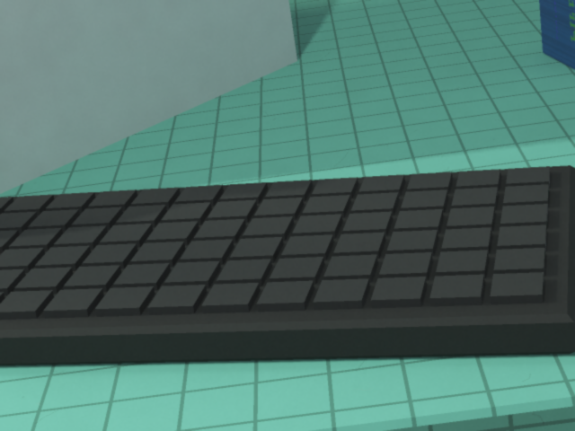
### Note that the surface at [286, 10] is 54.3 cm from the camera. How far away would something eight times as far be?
434.4 cm

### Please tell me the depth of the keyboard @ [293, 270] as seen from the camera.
32 cm

